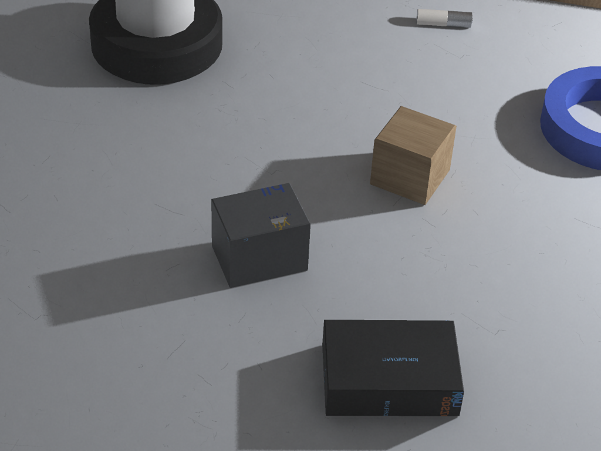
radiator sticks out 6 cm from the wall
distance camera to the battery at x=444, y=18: 124 cm
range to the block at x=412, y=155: 104 cm
